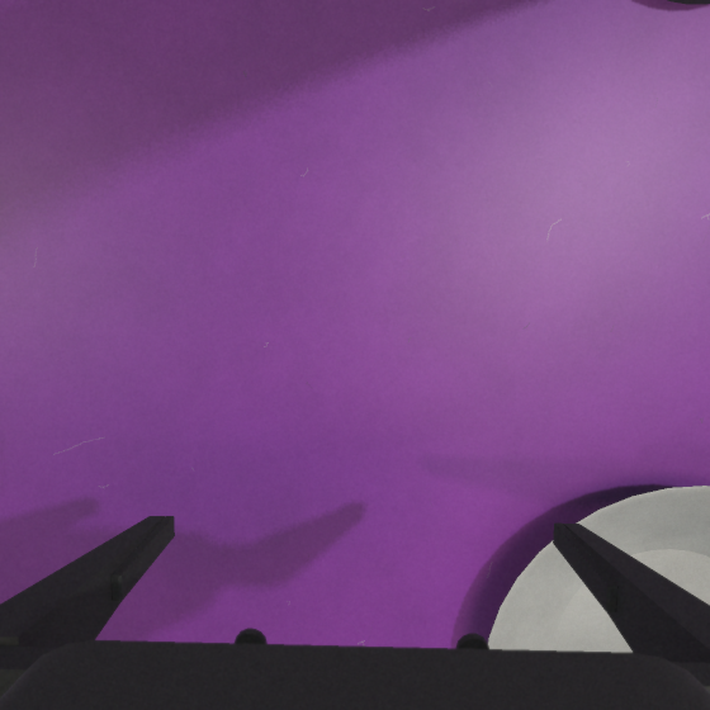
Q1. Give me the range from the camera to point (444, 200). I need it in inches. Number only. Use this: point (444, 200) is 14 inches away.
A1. 14

